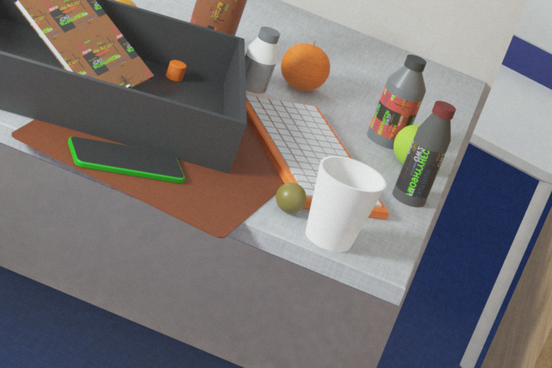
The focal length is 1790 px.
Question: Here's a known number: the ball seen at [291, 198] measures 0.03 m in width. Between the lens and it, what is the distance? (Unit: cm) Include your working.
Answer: True size ≈ 3.0 cm (as stated)
Opposite edges: (275, 197), (306, 197)
Size in pixels = 306 − 275 = 31 px
Distance from the camera = focal length × true size ÷ size in pixels = 1790 × 3.0 ÷ 31 = 173.2 cm
